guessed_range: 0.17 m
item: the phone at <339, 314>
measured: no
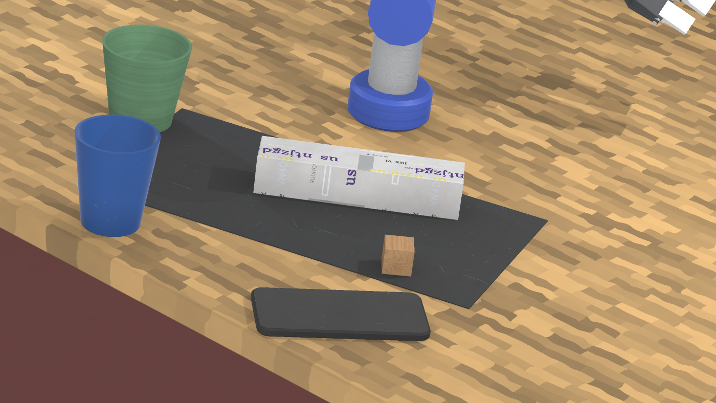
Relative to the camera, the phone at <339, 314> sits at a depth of 2.43 m.
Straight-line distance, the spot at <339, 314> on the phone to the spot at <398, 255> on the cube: 0.11 m.
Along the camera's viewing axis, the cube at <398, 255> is 2.5 m out.
